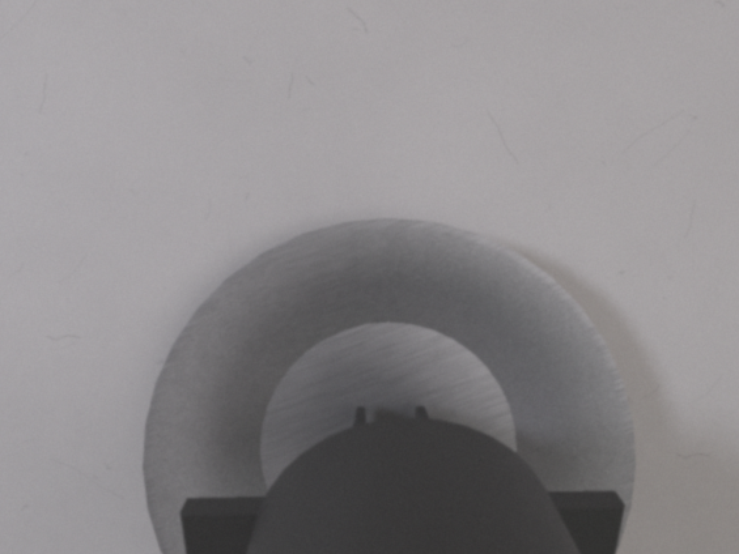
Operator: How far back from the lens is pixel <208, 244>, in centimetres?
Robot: 17.8 cm
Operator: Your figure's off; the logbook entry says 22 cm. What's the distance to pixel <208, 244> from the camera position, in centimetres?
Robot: 22 cm
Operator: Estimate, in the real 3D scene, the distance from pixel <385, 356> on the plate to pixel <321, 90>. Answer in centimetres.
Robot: 12.5 cm
